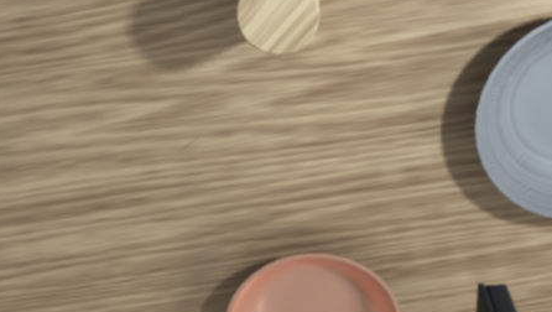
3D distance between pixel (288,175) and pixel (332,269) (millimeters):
80
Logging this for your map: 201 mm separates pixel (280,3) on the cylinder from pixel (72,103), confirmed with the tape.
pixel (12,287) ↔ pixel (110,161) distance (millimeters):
139
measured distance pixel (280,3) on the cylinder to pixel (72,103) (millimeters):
201
